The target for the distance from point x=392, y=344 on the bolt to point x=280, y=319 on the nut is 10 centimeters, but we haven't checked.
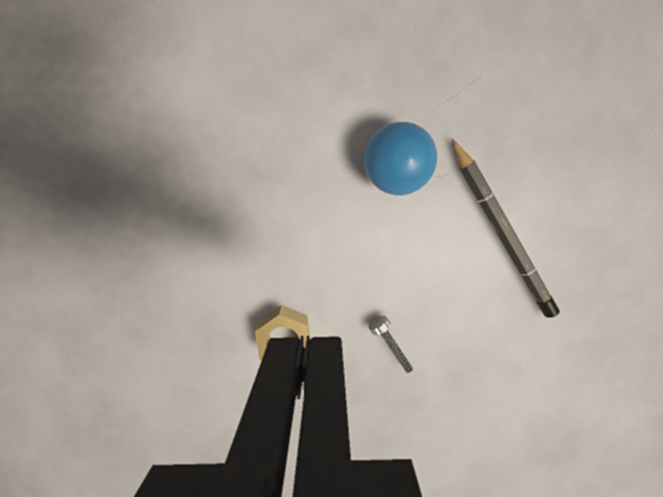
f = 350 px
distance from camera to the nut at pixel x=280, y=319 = 21 centimeters
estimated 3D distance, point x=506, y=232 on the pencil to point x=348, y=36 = 14.9 centimeters
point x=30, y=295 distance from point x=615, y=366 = 39.8 centimeters
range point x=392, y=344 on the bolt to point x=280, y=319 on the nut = 7.5 centimeters
